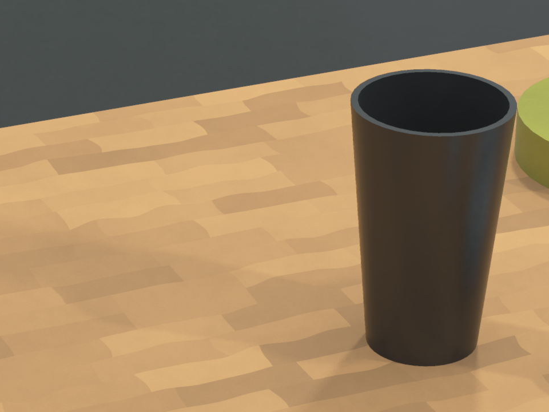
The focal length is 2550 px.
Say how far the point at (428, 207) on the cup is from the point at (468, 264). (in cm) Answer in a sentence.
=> They're about 3.5 centimetres apart.
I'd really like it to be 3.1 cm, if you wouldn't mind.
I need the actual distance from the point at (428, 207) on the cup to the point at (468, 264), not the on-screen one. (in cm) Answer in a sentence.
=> That's roughly 3.5 centimetres.
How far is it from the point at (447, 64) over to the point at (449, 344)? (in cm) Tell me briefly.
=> Looks like 32.2 centimetres.
